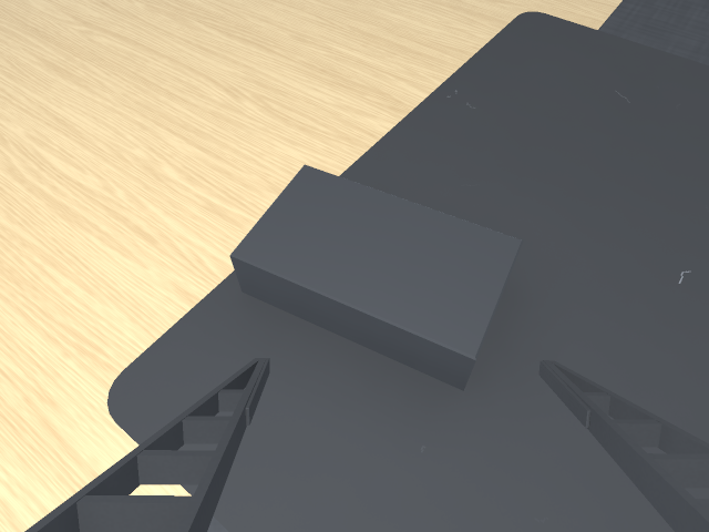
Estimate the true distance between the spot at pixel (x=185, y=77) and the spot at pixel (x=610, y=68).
They're about 127.9 cm apart.
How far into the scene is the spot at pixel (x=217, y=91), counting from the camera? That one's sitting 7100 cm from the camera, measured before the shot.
About 134.2 cm, going by the photo. Is 7100 cm a typo?
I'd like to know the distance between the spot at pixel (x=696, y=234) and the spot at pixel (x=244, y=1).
About 169.7 cm apart.
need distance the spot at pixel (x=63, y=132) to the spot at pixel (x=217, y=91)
roughly 39 cm
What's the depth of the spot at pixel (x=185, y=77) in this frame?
About 138.3 cm from the camera.
